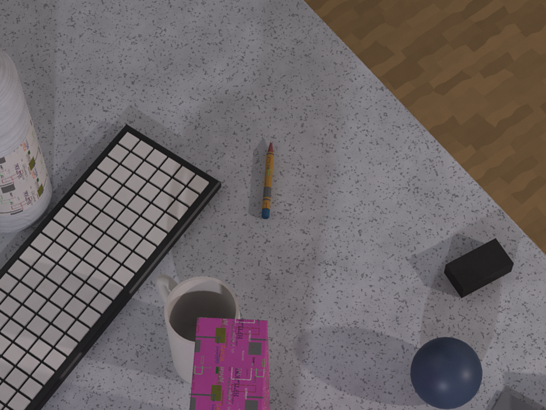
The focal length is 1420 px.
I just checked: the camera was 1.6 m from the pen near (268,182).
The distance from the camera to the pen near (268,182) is 1.6 m.
